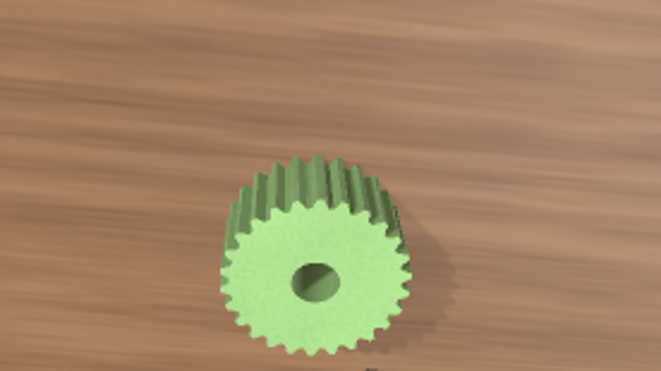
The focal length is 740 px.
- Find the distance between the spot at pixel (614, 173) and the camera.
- Depth: 13.3 centimetres.
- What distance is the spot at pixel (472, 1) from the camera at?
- 11.7 centimetres from the camera.
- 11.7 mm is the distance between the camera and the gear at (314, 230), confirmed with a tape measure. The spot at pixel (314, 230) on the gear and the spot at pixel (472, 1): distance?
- My estimate is 4.3 centimetres.
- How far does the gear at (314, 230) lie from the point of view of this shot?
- 11.7 mm can't be right. It looks like about 11.7 centimetres.
